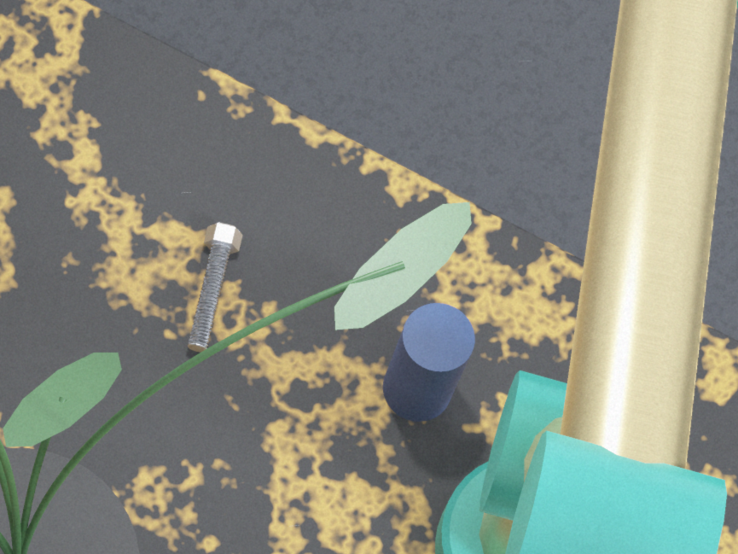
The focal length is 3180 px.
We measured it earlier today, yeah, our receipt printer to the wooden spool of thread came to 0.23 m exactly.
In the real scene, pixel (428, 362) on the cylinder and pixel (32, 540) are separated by 0.25 m, point to point.
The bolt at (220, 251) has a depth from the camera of 1.89 m.
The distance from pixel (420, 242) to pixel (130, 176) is 0.46 m.
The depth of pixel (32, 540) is 1.71 m.
